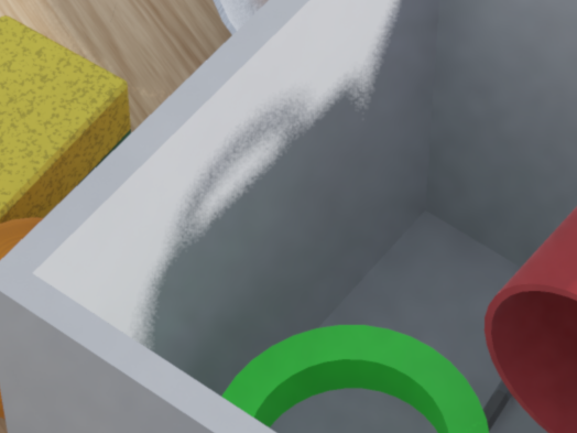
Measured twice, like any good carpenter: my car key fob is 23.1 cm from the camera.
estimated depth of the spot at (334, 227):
102.2 cm
